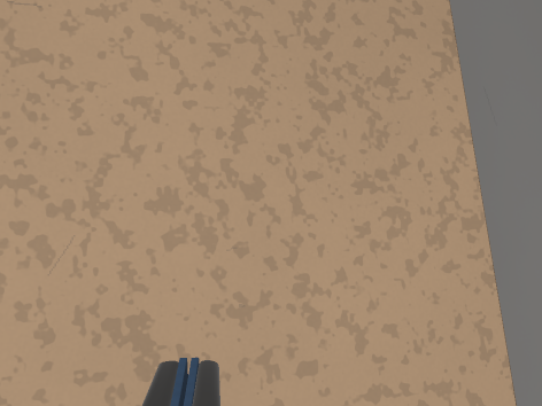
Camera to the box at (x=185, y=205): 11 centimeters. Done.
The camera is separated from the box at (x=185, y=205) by 11 centimeters.
